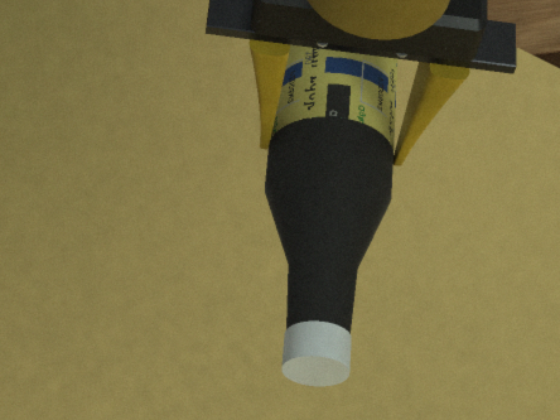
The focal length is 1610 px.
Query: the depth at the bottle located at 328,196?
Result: 72.8 centimeters
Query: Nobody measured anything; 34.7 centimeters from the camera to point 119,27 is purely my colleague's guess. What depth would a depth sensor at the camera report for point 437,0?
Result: 63.2 centimeters
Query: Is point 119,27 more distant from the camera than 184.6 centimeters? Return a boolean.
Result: False
